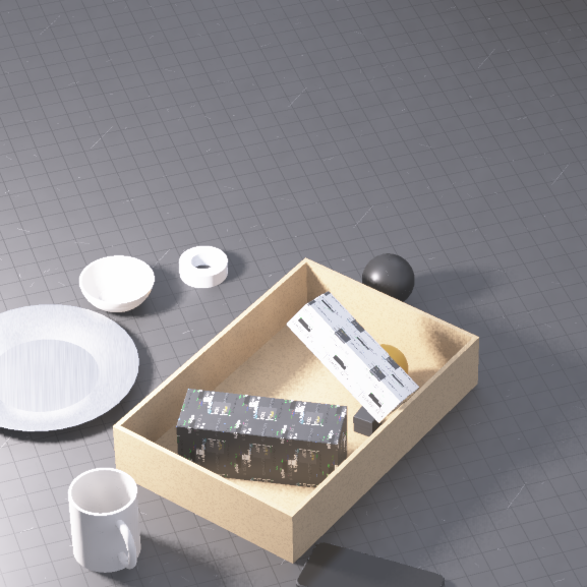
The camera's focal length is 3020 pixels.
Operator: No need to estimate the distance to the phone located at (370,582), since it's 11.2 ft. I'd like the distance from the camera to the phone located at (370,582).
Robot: 11.2 ft.
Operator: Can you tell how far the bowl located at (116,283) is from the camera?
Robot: 12.6 ft.
